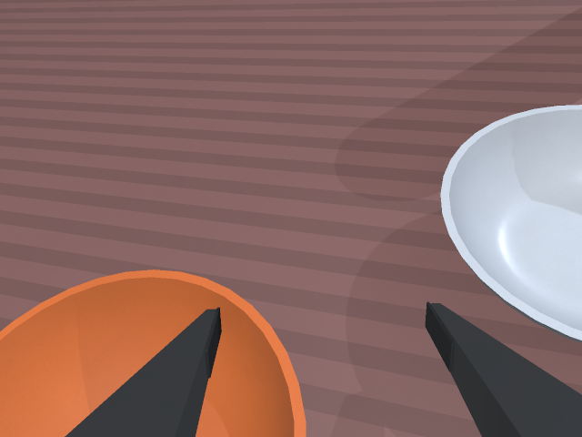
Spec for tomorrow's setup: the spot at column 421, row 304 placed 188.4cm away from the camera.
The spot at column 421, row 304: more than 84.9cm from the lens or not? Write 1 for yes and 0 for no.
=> 0
